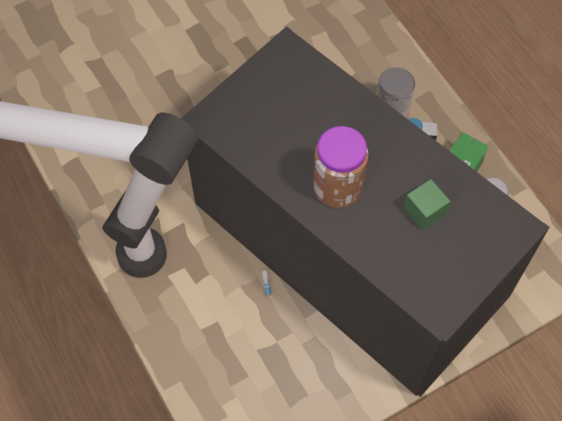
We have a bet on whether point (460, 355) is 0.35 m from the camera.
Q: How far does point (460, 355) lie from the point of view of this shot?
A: 1.66 m.
